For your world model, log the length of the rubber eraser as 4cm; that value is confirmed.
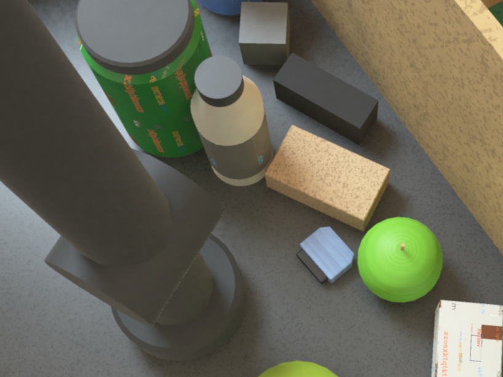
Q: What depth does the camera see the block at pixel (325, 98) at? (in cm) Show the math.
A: True size ≈ 8.1 cm
Edge pixels: (279, 72), (372, 124)
Size in pixels = sqrt((372 - 279)^2 + (124 - 72)^2) = 107 px
Focal length ≈ 930 px
Depth = focal length * true size / size in pixels = 930 * 8.1 / 107 = 70.4 cm
